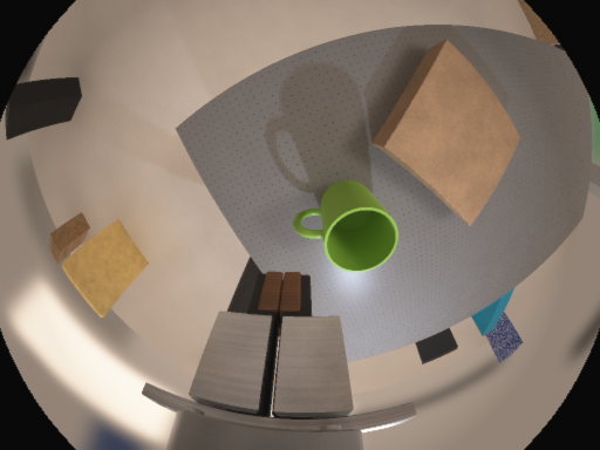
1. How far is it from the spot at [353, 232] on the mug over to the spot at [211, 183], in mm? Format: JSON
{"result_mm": 236}
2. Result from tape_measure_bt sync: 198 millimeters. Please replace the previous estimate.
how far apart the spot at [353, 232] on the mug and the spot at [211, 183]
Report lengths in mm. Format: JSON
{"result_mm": 198}
